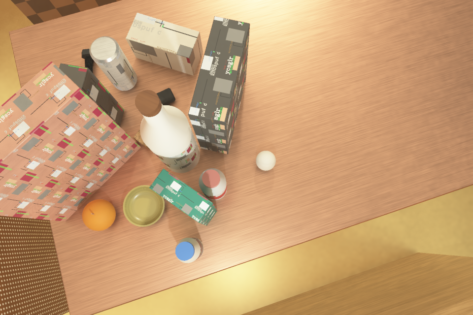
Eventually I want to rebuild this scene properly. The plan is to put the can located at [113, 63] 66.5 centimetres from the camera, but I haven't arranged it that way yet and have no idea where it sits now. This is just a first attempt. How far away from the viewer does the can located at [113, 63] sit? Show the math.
Physical span ~ 5.1 cm
Edge pixels: (103, 71), (124, 55)
Span in the image = sqrt((124 - 103)**2 + (71 - 55)**2) = 26 px
Focal length ~ 360 px
Depth = focal length * physical span / span in the image = 360 * 5.1 / 26 = 70.6 cm
